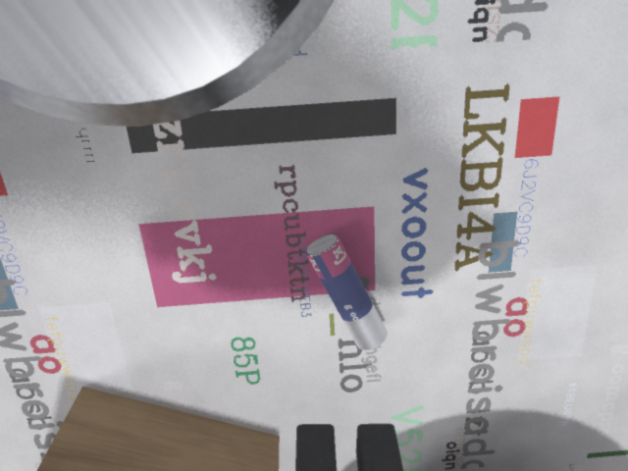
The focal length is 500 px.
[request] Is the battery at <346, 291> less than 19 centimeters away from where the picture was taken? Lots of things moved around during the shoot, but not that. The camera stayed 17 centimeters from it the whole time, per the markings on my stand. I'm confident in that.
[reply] yes
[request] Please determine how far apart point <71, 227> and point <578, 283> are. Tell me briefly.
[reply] Straight line: 18.2 centimeters.
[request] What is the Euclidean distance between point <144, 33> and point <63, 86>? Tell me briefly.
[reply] 1.2 centimeters
